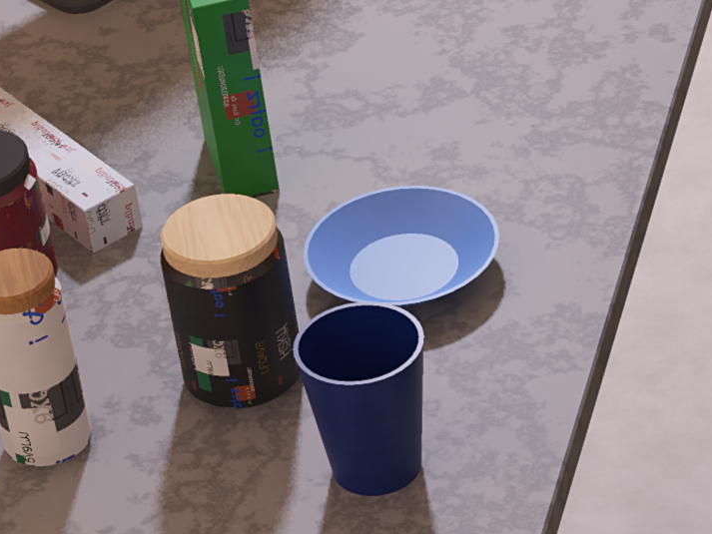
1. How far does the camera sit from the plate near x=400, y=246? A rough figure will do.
2.4 m
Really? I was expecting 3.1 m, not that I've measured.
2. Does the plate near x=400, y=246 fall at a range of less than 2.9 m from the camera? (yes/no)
Yes
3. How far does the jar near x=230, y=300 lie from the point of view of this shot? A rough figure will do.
2.3 m
